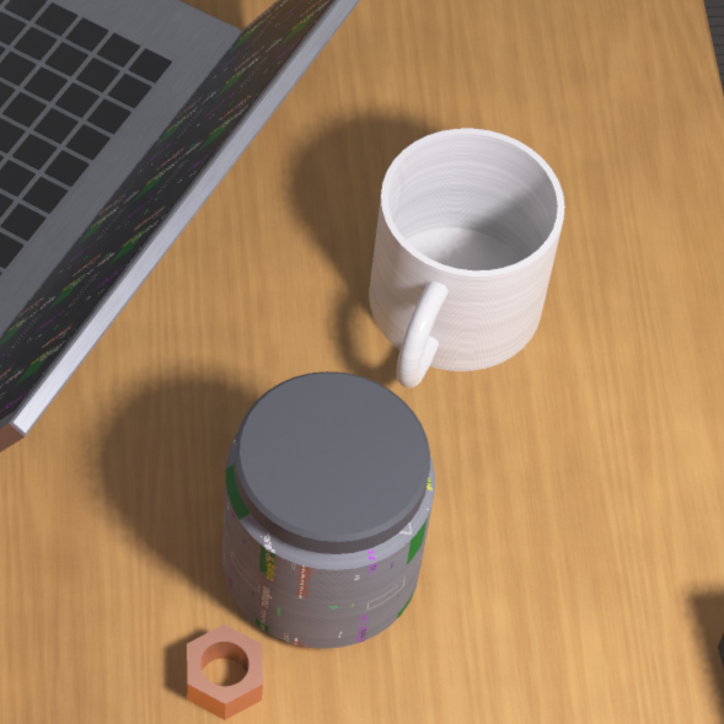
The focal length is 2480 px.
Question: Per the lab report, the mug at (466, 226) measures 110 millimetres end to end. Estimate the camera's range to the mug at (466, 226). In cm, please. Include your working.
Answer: Actual size ≈ 11.0 cm (your figure)
Endpoints: (452, 368), (481, 130)
Apparent size = sqrt((481 - 452)^2 + (368 - 130)^2) = 240 px
Depth = focal length * actual size / apparent size = 2480 * 11.0 / 240 = 113.7 cm
